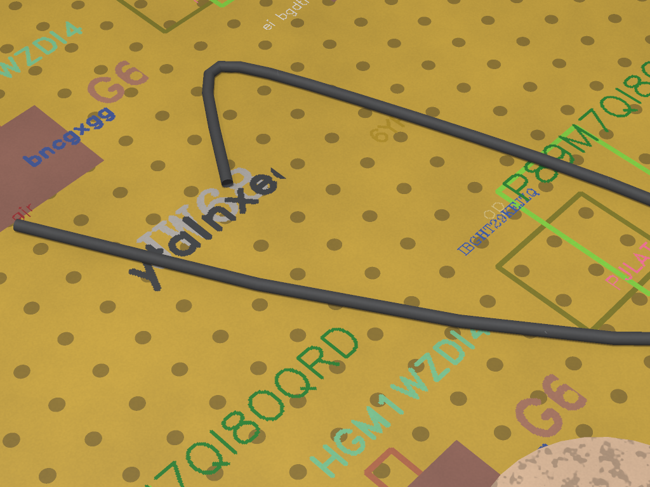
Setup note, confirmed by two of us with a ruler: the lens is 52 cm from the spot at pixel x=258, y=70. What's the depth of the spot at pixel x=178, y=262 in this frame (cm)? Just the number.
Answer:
46
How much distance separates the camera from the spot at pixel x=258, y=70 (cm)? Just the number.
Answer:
52
